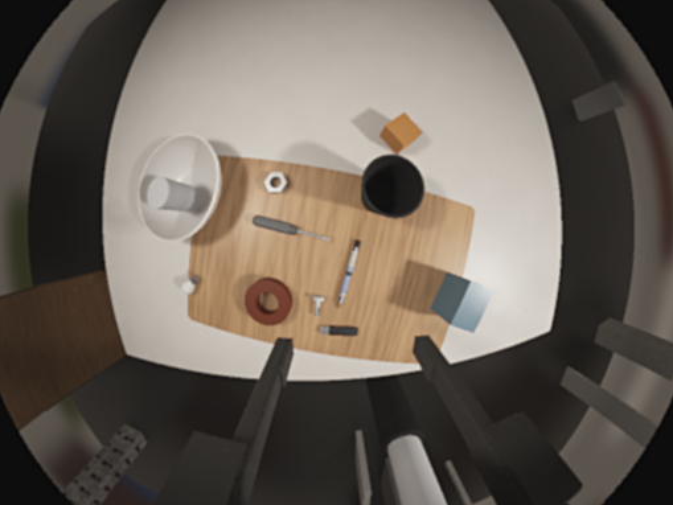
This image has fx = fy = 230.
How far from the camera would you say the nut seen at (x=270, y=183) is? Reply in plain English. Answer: Around 11.1 inches.
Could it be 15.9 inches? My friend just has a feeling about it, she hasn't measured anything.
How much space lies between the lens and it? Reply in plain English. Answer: About 11.1 inches.
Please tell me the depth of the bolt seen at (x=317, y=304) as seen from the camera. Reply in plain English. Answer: Around 11.7 inches.
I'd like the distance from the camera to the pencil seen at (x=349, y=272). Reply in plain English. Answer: Maybe 11.7 inches.
